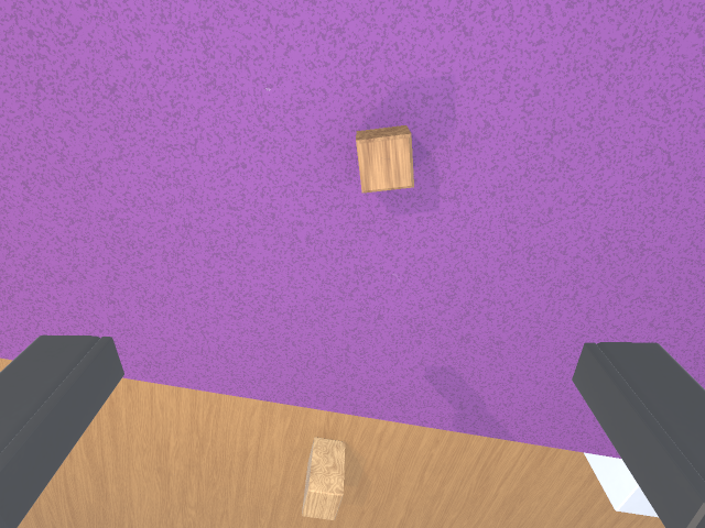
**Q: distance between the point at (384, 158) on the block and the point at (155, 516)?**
225 centimetres.

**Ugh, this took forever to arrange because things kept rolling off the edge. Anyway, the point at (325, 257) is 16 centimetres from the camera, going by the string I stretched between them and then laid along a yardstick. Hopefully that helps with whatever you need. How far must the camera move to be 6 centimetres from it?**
10 centimetres.

